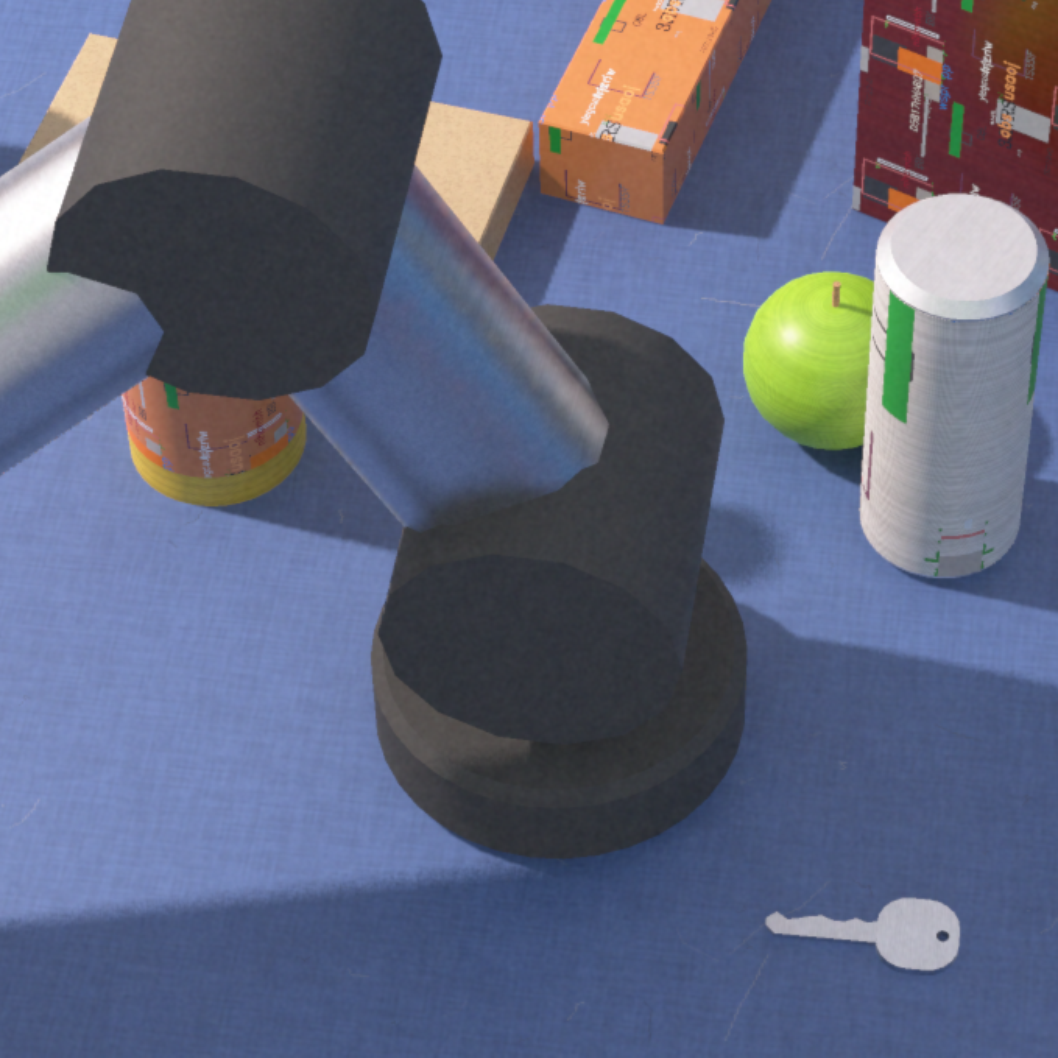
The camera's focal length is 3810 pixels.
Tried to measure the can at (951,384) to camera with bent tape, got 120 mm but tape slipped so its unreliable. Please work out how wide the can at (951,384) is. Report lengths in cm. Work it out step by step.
Depth: about 119.6 cm
Opposite edges: (868, 376), (1034, 395)
Apparent span = sqrt((1034 - 868)^2 + (395 - 376)^2) = 167 px
Physical span = depth * apparent span / focal length = 119.6 * 167 / 3810 = 5.2 cm
